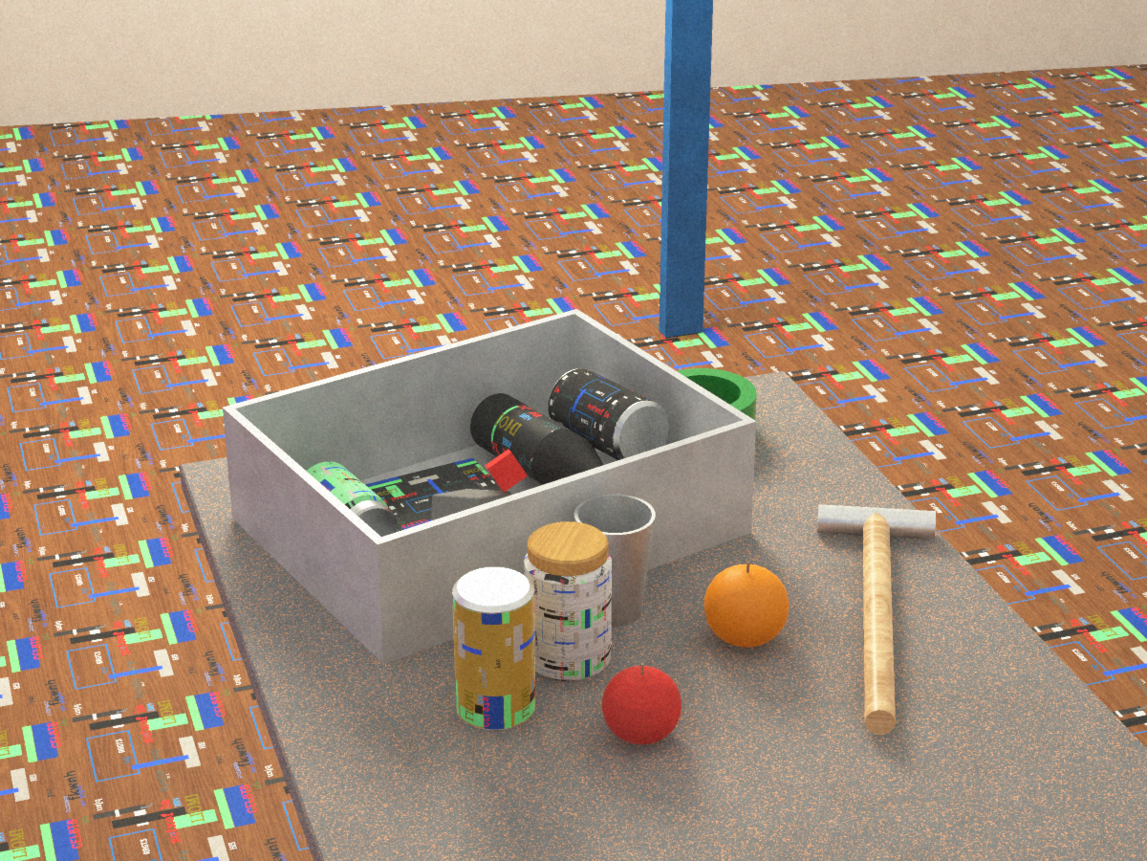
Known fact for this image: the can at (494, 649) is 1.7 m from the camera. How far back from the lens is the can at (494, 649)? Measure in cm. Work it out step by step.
Distance ≈ 170.0 cm (as stated)
There's nothing to calculate: the depth is 170.0 cm.
